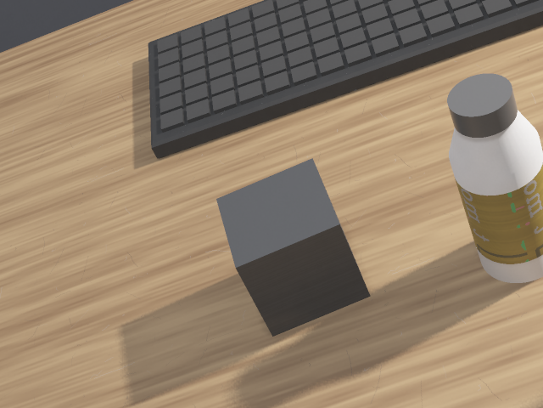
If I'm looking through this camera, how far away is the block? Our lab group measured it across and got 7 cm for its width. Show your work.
Physical size: about 7.0 cm (your figure)
Edge pixels: (237, 270), (341, 227)
Apparent size = sqrt((341 - 237)^2 + (270 - 227)^2) = 113 px
Focal length: about 1060 px
Depth = focal length * physical size / apparent size = 1060 * 7.0 / 113 = 65.7 cm
